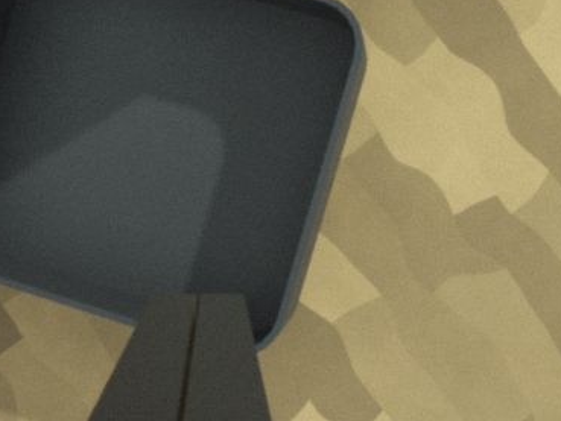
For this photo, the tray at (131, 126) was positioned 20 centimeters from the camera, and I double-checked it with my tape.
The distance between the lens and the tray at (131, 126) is 20 centimeters.
